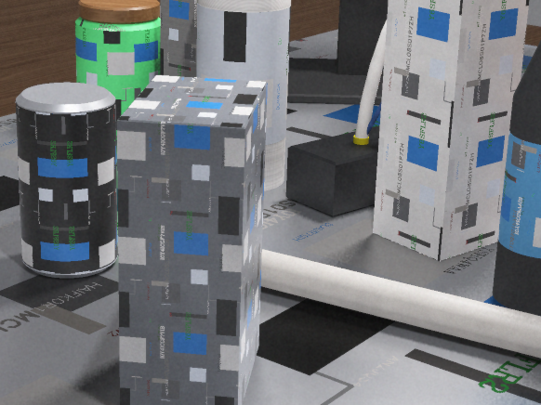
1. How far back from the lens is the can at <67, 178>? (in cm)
around 78.4 centimeters
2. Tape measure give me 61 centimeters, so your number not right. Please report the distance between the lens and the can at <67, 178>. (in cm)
61 centimeters
